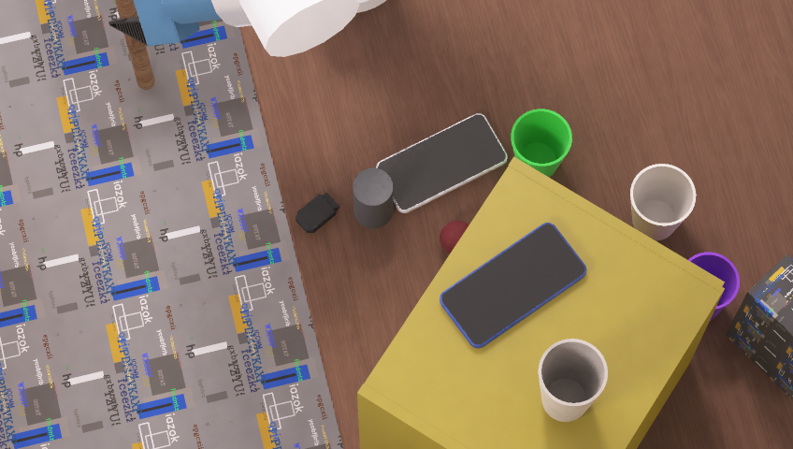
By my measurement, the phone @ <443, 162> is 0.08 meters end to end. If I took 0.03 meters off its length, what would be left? 0.05 meters.
